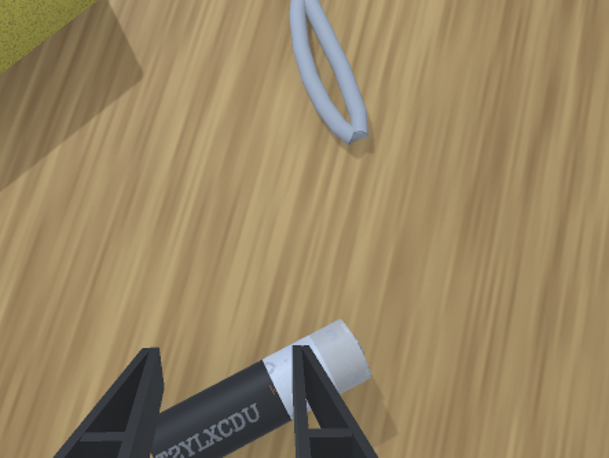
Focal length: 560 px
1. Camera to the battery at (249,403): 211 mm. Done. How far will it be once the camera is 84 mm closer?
127 mm
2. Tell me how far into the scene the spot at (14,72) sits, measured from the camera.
262 mm
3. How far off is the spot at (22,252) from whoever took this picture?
244 mm
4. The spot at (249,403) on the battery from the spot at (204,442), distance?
22 mm
